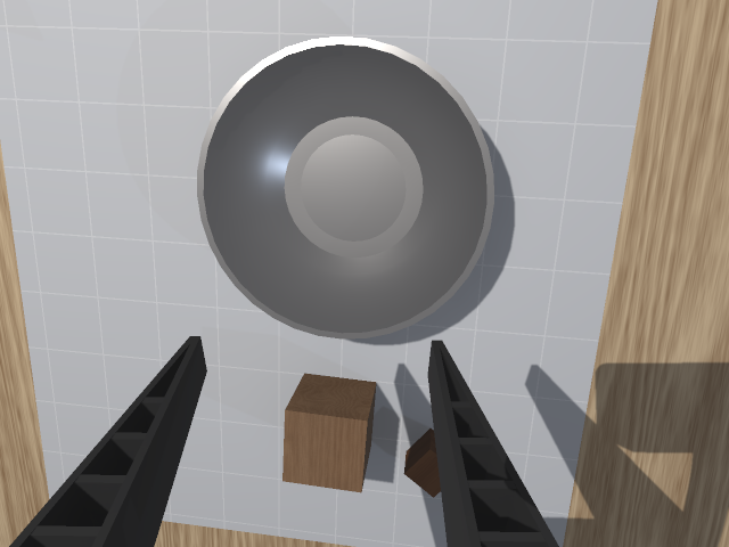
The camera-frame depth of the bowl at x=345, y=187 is 27 centimetres.
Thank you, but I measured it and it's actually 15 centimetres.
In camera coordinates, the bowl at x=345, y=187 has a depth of 15 centimetres.
